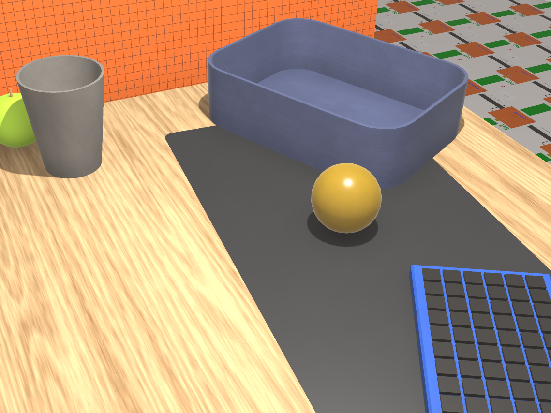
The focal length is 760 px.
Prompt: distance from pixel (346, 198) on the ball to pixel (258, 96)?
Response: About 21.1 centimeters.

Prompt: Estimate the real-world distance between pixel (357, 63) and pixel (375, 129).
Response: About 25 centimeters.

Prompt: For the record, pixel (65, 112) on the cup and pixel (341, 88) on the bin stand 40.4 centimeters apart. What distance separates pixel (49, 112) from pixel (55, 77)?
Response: About 8 centimeters.

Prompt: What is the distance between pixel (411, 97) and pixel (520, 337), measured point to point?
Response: About 43.6 centimeters.

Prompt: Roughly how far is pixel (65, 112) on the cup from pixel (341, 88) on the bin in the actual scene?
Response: 40.4 centimeters.

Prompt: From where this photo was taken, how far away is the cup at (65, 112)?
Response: About 78.9 centimeters.

